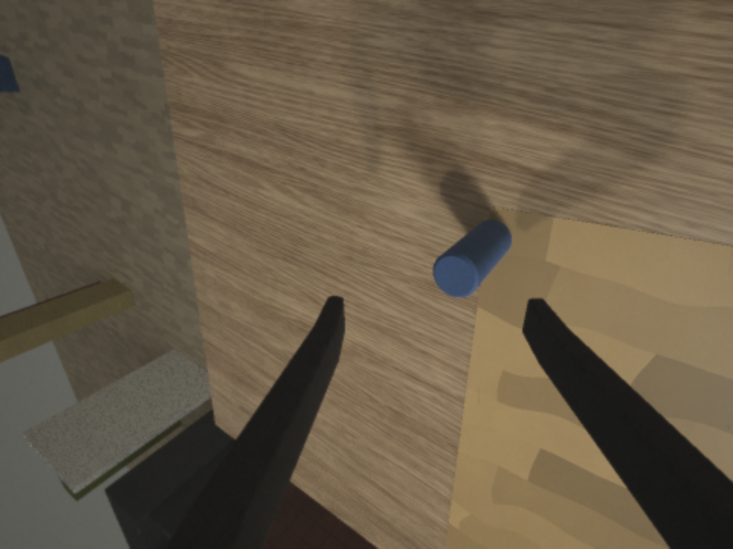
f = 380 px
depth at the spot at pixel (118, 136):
197.5 cm
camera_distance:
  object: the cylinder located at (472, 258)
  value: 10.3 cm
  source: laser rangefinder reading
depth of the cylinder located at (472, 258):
10.3 cm
